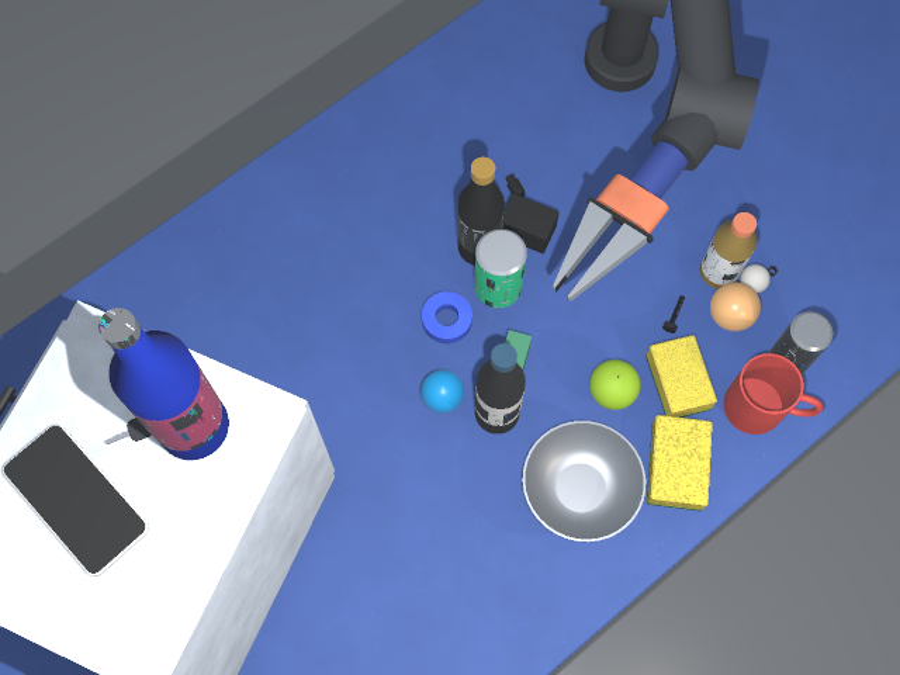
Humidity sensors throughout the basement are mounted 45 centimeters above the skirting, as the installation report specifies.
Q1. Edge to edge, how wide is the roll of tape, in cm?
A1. approximately 7 centimeters

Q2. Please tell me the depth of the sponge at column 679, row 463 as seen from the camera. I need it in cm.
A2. approximately 151 centimeters

